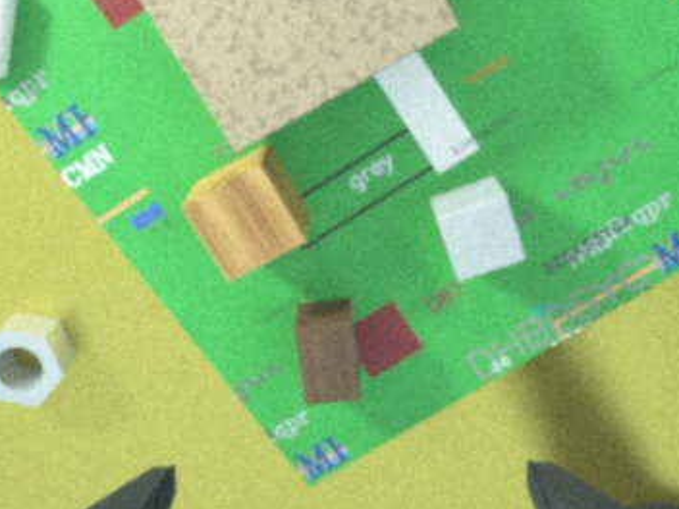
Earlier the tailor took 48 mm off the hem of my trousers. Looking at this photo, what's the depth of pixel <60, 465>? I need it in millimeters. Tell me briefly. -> Estimated at 456mm.
